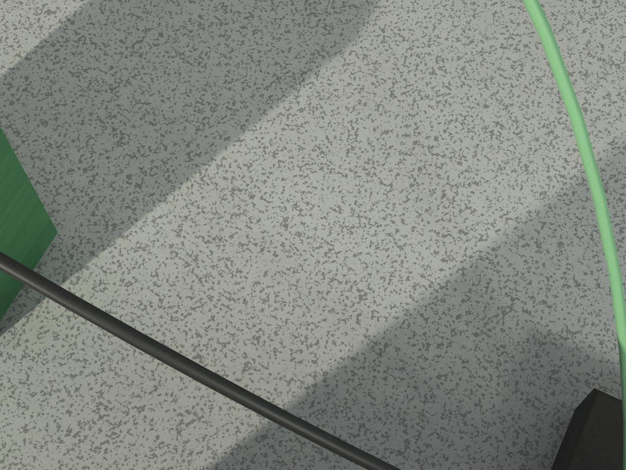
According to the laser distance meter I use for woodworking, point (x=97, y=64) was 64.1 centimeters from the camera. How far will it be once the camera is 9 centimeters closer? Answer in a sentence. It works out to 55.1 centimeters.
